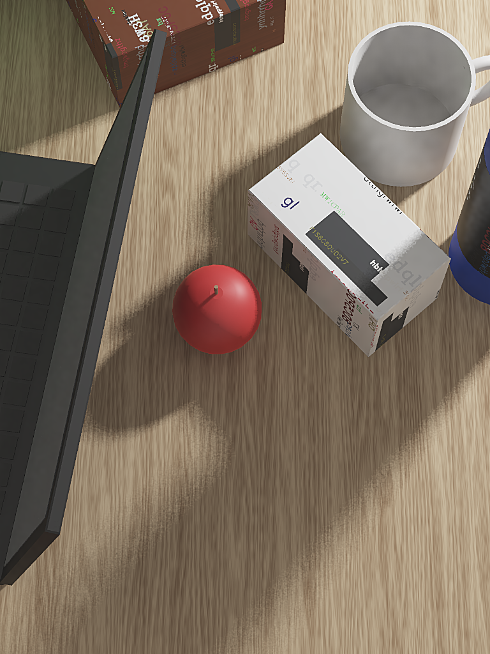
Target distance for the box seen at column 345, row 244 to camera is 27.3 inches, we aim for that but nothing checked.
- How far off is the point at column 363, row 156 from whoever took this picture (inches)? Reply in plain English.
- It's 37.5 inches away.
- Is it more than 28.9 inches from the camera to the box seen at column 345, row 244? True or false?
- true
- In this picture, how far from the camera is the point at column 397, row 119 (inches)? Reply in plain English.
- 38.8 inches from the camera.
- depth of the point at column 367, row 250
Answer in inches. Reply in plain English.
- Close to 34.4 inches.
